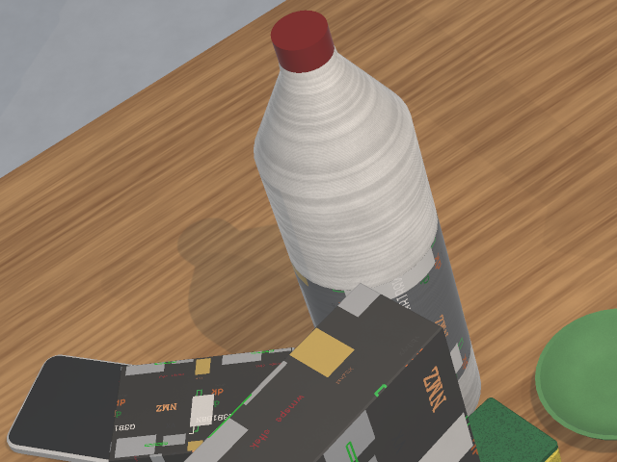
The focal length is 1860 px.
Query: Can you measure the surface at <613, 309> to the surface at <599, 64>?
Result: 24.6 centimeters
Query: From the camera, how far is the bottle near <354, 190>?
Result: 97.5 centimeters
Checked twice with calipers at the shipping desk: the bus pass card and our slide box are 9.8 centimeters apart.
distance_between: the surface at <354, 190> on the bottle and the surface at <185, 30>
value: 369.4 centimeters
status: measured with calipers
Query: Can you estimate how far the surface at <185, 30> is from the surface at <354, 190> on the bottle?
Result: 369.4 centimeters
